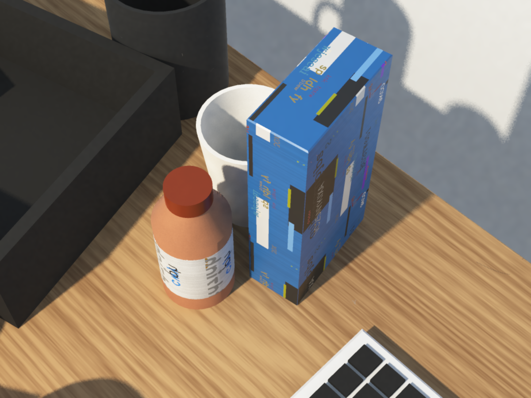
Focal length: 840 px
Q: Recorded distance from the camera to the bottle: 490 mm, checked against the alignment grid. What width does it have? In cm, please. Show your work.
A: Distance ≈ 49.0 cm (from the question)
Endpoints: (154, 240), (233, 234)
Span in the image = √((233 - 154)² + (240 - 234)²) = 79 px
True span = distance · span in the image / focal length = 49.0 · 79 / 840 = 4.6 cm
